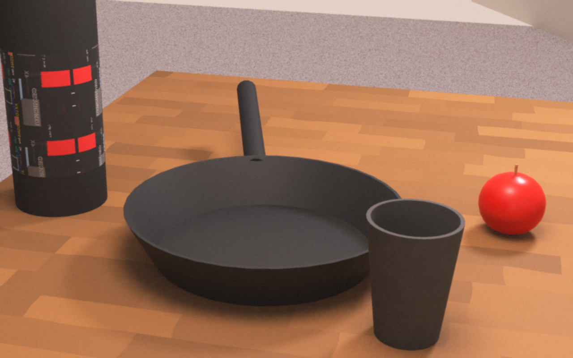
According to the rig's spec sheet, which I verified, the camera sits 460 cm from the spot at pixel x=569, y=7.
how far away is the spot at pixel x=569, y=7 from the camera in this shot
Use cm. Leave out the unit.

460

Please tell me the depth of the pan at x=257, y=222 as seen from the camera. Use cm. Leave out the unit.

83

